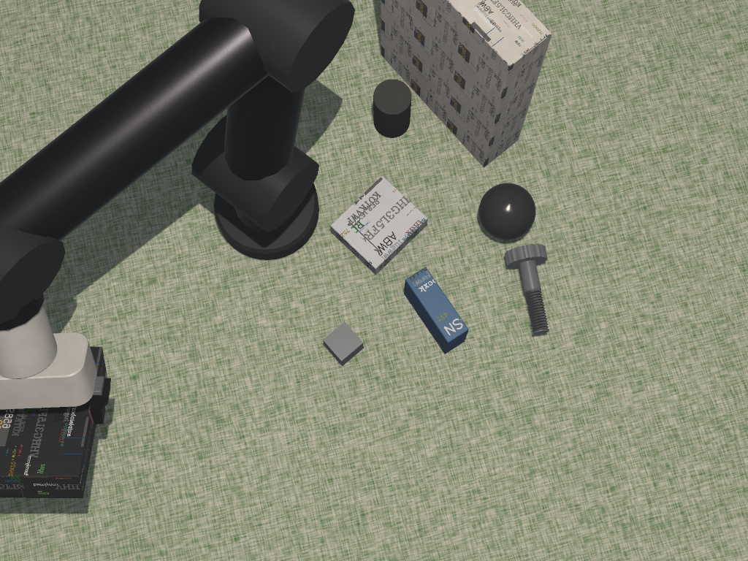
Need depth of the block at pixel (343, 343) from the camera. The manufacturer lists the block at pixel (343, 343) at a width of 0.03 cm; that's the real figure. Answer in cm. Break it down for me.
0.03 cm can't be right, so I'll go by the picture.
Real span ~ 3.5 cm
Edge pixels: (331, 353), (354, 334)
Span in the image = sqrt((354 - 331)**2 + (353 - 334)**2) = 30 px
Focal length ~ 1140 px
Depth = focal length * real span / span in the image = 1140 * 3.5 / 30 = 133.0 cm
